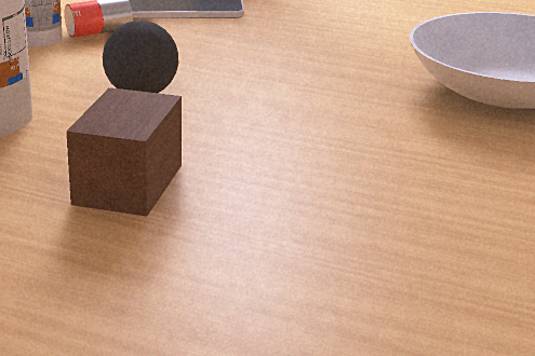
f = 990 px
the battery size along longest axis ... 7 cm.
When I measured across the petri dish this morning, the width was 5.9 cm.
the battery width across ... 3 cm.
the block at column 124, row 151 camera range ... 64 cm.
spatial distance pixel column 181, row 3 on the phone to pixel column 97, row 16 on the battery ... 12 cm.
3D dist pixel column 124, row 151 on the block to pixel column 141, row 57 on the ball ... 18 cm.
